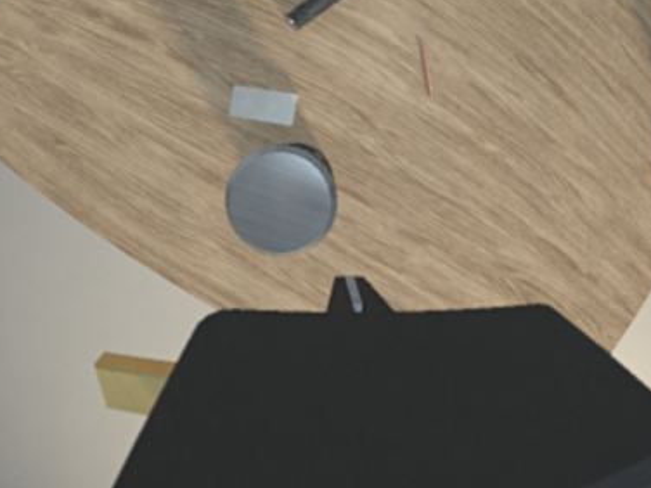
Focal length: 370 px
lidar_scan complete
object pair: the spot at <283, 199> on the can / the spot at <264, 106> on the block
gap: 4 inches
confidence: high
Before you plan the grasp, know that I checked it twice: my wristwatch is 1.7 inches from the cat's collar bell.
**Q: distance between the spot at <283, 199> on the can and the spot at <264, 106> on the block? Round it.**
4 inches.

